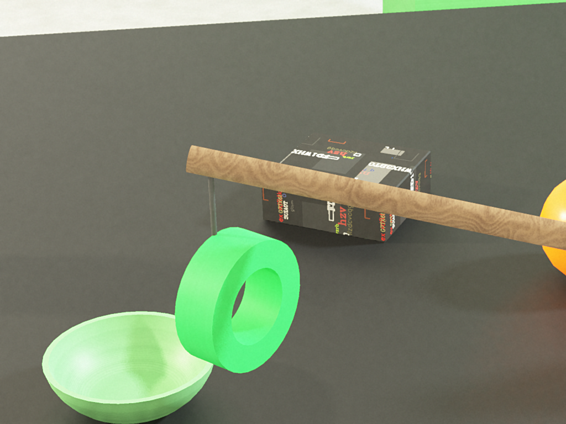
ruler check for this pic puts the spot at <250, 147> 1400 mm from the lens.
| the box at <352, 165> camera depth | 1269 mm |
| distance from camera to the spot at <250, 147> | 1400 mm |
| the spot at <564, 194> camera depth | 1131 mm |
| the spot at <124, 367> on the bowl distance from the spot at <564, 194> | 340 mm |
